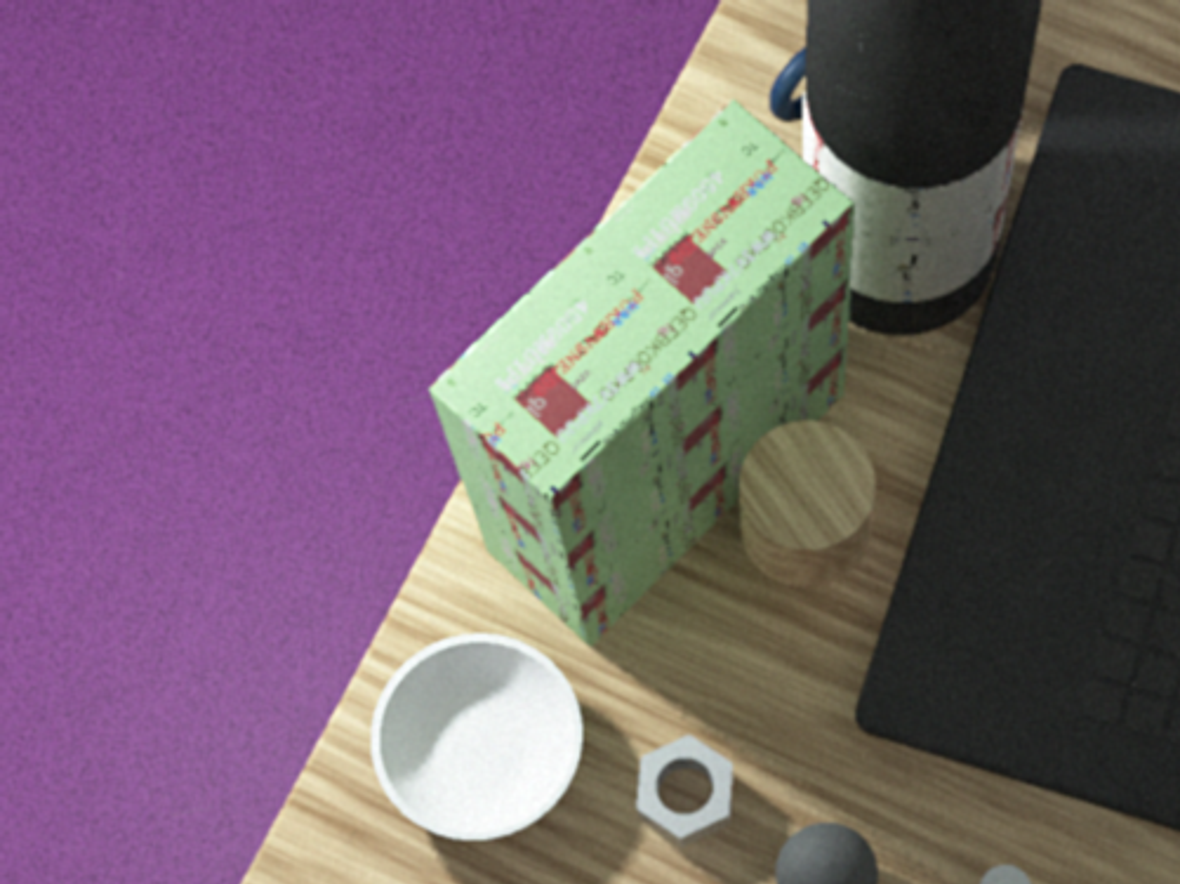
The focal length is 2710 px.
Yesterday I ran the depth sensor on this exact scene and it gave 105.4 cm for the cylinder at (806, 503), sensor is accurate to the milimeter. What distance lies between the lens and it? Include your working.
Depth ≈ 105.4 cm (your figure)
No estimate is needed, so the answer is 105.4 cm.
